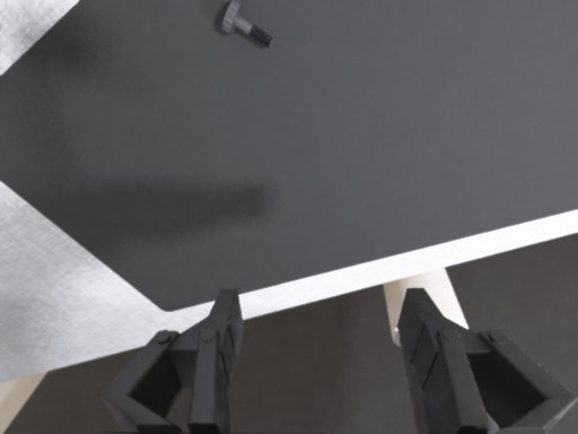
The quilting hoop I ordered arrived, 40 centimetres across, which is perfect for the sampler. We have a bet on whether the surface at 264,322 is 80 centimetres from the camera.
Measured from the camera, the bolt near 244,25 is 18.4 centimetres away.
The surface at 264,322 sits 72.1 centimetres from the camera.
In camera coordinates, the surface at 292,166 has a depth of 25.9 centimetres.
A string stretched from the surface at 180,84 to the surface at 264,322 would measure 61.6 centimetres.
